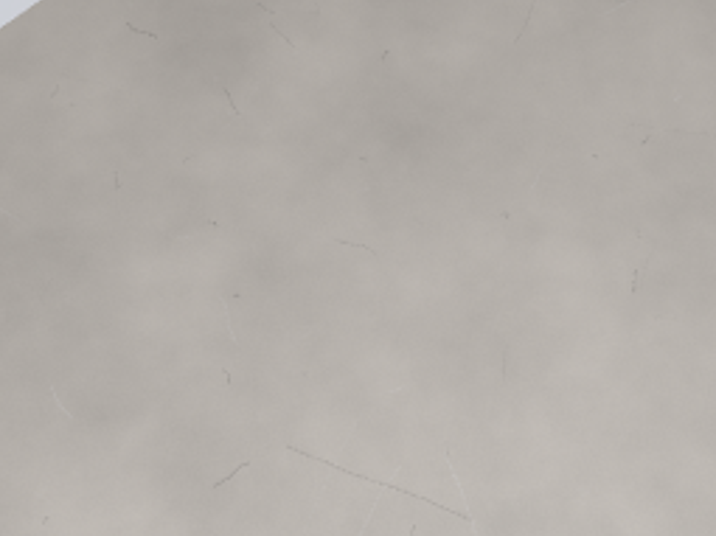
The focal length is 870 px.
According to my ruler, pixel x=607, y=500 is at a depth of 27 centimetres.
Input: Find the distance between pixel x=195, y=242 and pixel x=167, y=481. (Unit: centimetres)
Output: 8.8 centimetres
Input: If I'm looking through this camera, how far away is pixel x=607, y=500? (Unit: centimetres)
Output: 27 centimetres
